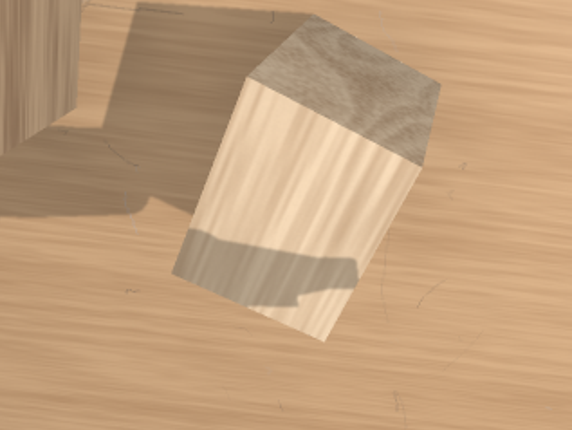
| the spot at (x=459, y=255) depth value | 10 inches |
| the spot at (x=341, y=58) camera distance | 8 inches |
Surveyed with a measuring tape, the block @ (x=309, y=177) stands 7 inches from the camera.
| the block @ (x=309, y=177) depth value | 7 inches |
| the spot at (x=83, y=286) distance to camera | 12 inches |
